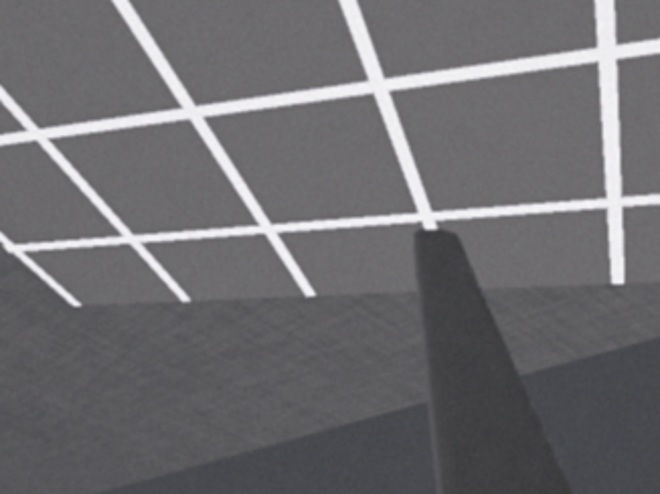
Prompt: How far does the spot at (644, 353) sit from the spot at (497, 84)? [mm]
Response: The distance is about 2008 mm.

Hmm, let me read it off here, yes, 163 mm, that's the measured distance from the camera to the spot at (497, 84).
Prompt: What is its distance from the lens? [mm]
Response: That's given as 163 mm.

